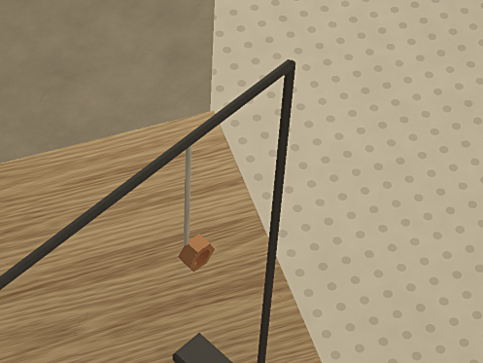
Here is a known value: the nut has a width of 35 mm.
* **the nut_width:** 35 mm
